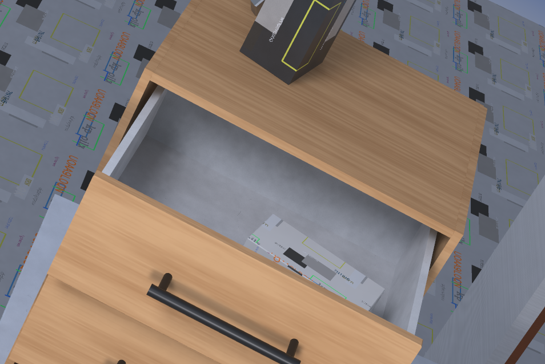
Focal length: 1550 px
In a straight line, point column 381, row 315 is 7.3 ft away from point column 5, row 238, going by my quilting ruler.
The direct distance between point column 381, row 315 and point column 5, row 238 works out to 7.3 ft.
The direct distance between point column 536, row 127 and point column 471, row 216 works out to 2.8 ft.
